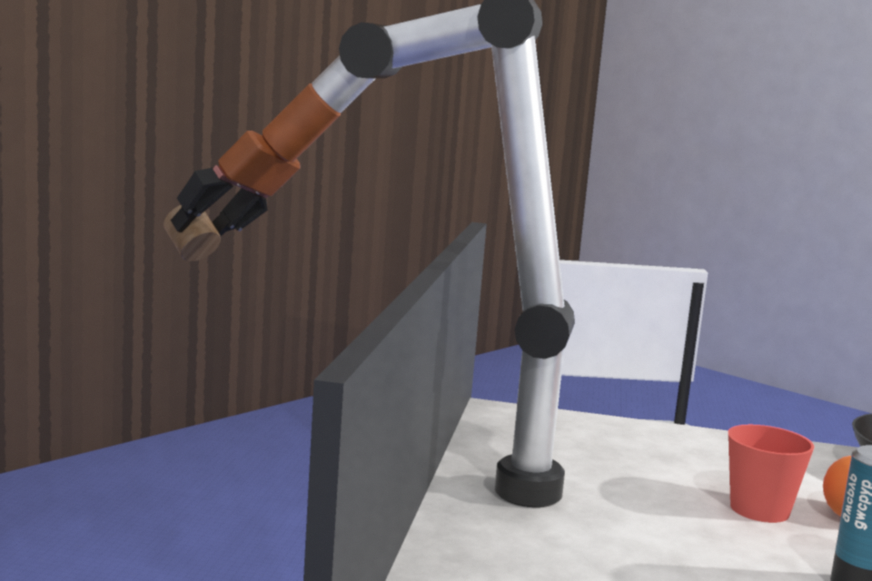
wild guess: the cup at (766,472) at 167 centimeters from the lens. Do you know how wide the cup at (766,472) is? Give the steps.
Distance from the camera ≈ 110.6 cm
Opposite edges: (728, 461), (801, 485)
Span in the image = √((801 − 728)² + (485 − 461)²) = 77 px
Focal length ≈ 1050 px
Actual span = distance from the camera × span in the image ÷ focal length = 110.6 × 77 ÷ 1050 = 8.1 cm
